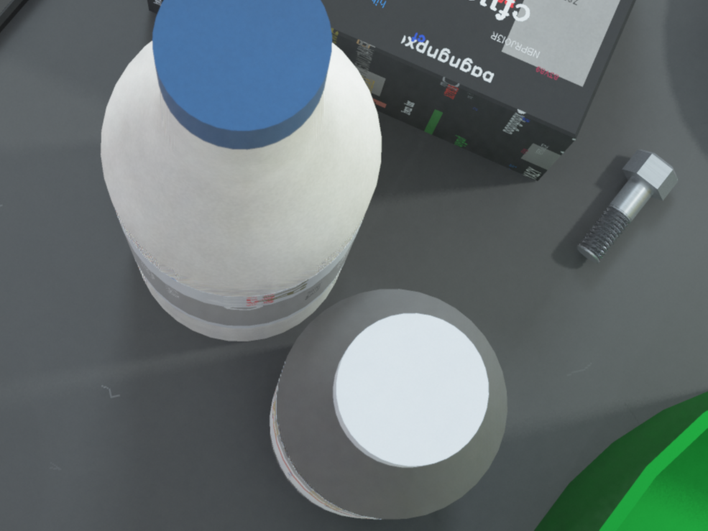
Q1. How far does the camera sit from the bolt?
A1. roughly 54.6cm

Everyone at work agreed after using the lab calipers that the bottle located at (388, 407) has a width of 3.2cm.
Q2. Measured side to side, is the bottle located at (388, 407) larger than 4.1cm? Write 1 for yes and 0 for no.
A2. 0

